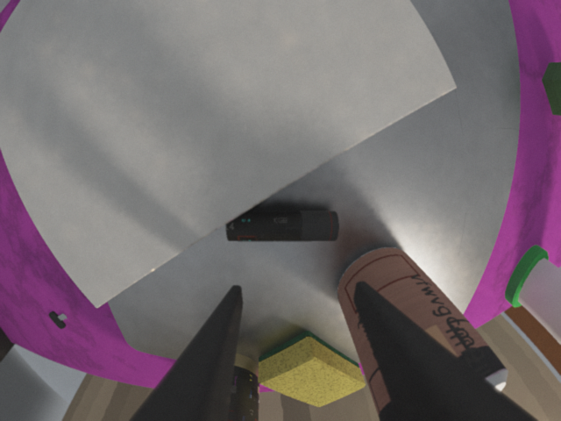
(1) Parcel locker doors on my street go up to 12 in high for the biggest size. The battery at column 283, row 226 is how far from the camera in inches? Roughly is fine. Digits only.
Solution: 5
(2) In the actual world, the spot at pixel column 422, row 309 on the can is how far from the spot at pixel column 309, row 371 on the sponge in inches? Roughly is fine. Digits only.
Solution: 5
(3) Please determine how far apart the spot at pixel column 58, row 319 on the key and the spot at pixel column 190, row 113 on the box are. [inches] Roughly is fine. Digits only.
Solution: 13
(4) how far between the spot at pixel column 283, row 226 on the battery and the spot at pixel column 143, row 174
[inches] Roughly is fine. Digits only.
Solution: 3
